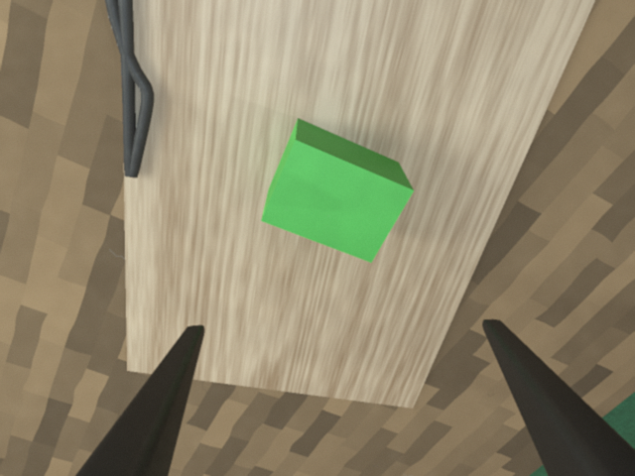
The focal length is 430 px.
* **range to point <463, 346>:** 0.288 m
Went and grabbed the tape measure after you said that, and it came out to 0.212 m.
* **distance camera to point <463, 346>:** 0.212 m
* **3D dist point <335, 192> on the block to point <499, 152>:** 0.07 m
